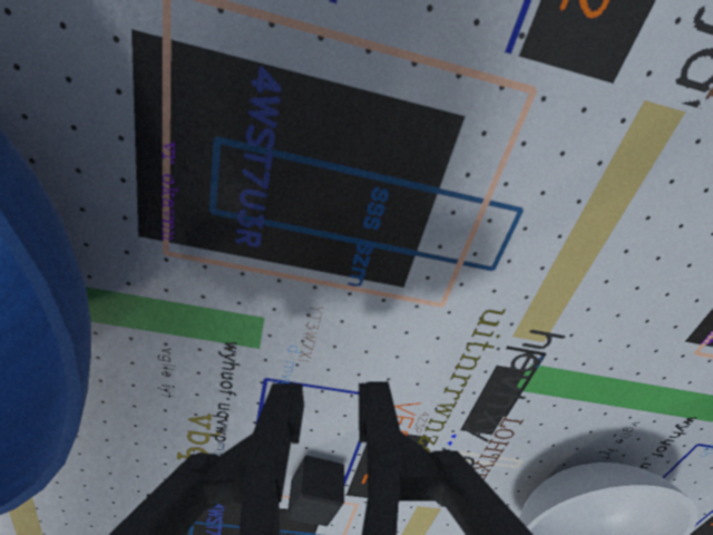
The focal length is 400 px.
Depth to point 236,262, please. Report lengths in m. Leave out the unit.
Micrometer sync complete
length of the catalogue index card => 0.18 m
0.143
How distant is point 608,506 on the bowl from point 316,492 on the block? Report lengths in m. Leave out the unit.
0.164
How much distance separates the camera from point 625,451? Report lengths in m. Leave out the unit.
0.203
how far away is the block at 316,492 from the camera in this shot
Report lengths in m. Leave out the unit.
0.184
